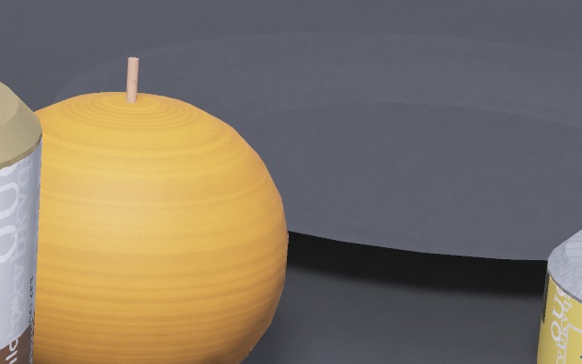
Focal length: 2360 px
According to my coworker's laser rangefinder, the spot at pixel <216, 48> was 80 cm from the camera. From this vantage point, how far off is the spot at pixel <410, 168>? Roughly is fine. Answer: 72 cm.
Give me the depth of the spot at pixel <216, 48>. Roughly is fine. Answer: 80 cm.
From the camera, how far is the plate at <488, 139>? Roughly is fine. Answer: 75 cm.
